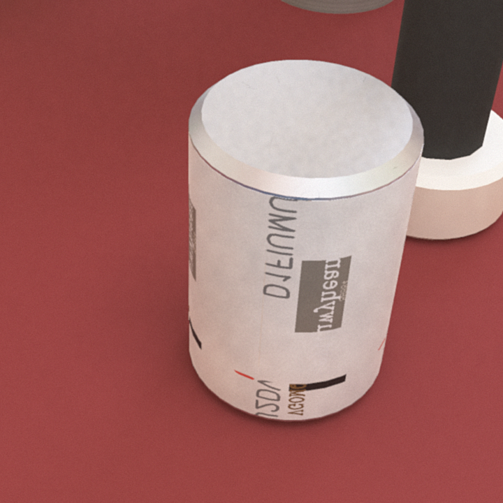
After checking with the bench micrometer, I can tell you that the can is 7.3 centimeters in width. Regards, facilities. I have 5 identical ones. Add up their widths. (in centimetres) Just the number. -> 36.5
